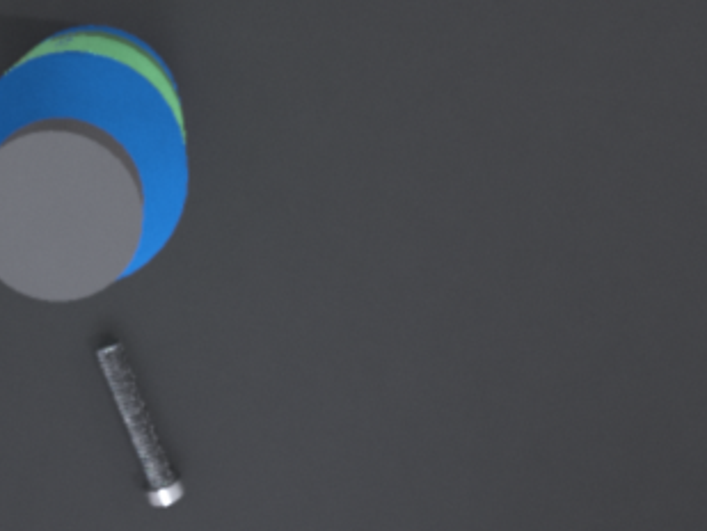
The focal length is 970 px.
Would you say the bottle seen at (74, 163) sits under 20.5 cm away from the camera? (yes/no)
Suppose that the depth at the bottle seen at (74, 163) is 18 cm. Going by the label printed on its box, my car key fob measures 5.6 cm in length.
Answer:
yes
